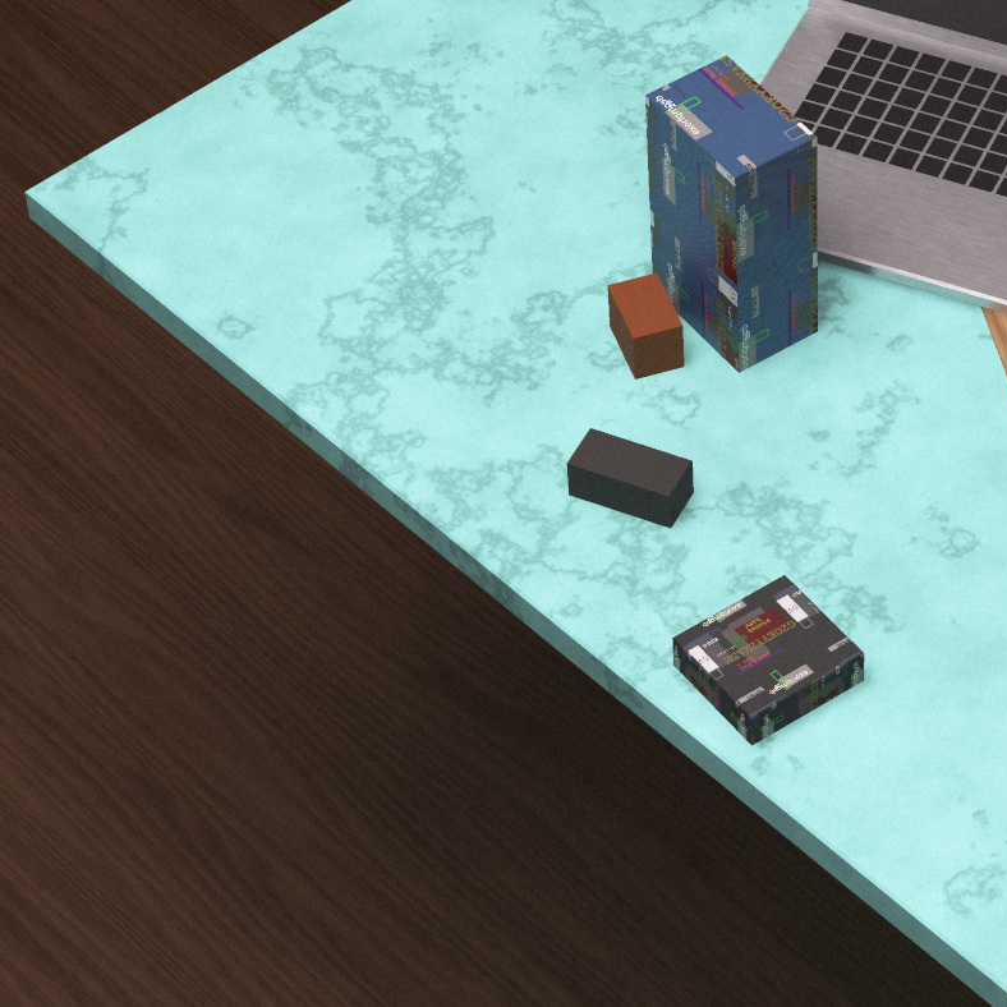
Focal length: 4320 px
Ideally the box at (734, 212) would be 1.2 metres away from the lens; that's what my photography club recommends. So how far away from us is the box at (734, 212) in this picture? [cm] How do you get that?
True span ≈ 20.0 cm
Opposite edges: (728, 58), (741, 370)
Span in pixels = √((741 - 728)² + (370 - 58)²) = 312 px
Distance = focal length × true span / span in pixels = 4320 × 20.0 / 312 = 276.9 cm
